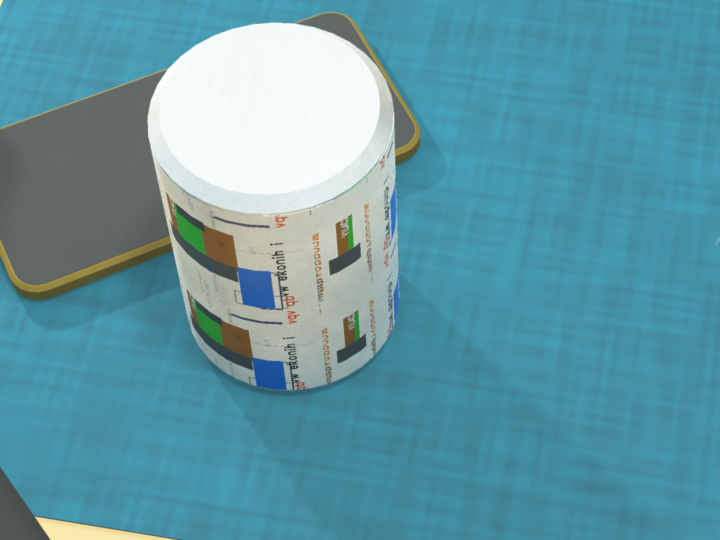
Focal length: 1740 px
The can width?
approximately 7.2 cm
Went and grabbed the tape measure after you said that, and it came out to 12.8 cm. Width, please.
12.8 cm
